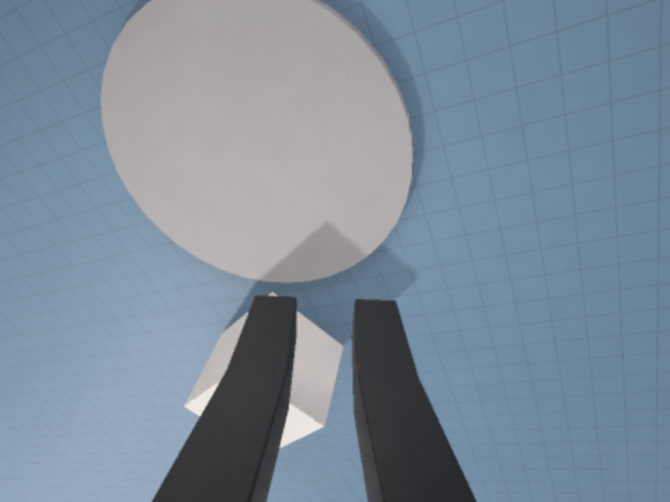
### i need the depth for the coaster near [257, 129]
142 mm.

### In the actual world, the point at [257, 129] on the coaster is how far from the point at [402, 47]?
49 mm.

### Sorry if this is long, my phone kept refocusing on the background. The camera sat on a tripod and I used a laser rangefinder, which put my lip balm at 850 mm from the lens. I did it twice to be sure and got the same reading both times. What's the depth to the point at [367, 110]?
132 mm.

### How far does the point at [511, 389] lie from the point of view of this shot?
196 mm.

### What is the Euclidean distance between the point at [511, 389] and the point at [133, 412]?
208 mm.

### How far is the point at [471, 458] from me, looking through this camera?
231 mm.

